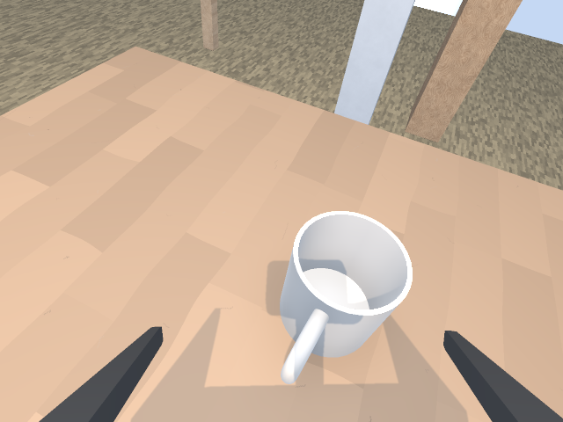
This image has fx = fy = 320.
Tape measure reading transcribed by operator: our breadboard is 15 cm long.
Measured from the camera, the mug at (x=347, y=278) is 27.4 cm away.
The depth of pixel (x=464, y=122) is 221.9 cm.
